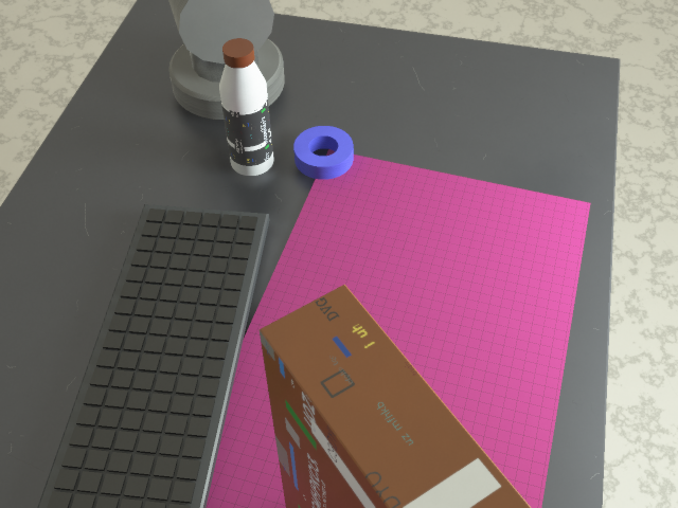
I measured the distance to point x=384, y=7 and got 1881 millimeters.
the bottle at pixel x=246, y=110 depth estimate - 621 millimeters
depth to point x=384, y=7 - 1881 millimeters
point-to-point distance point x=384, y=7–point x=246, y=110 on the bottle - 1346 millimeters
